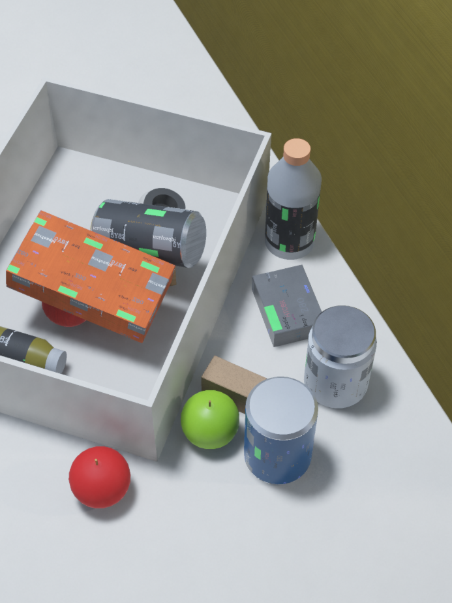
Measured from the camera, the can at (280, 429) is 107.5 cm away.
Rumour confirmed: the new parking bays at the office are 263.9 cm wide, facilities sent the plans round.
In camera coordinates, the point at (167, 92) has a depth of 150.8 cm.
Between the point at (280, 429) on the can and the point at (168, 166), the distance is 46.3 cm.
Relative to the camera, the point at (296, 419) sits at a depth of 108.2 cm.
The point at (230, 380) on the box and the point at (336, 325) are 13.5 cm apart.
